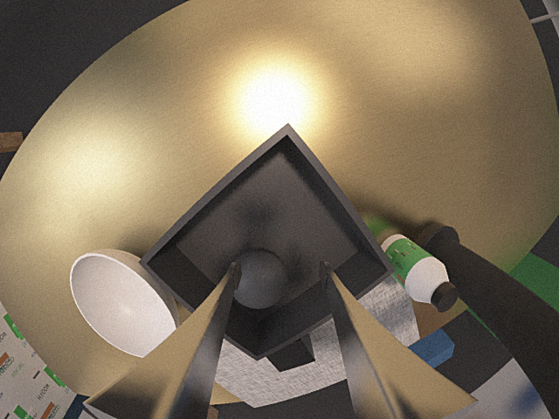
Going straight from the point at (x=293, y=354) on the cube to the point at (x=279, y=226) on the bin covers 173 mm.
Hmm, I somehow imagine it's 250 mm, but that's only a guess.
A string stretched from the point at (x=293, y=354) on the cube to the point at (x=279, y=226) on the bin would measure 173 mm.
